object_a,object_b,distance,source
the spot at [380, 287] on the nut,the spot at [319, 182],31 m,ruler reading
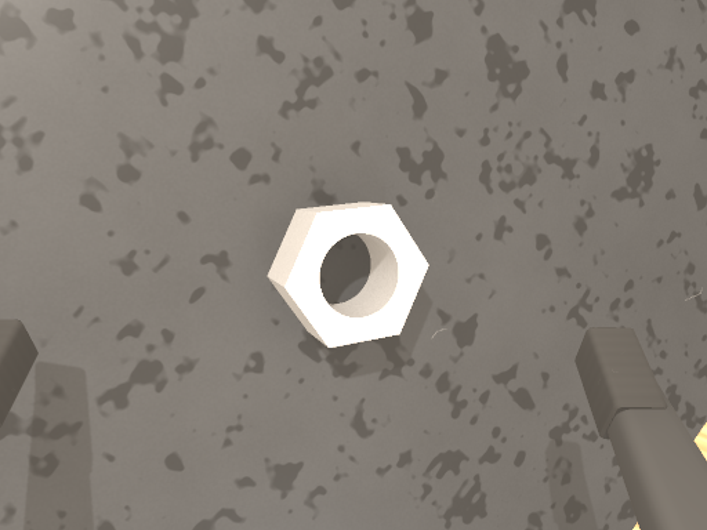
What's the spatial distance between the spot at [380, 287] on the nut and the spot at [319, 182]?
That 31 m doesn't fit this picture. I'd estimate 31 millimetres.
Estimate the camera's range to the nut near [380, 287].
154 millimetres.
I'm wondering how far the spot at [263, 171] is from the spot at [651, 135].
127 millimetres.
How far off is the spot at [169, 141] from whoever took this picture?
139 millimetres.
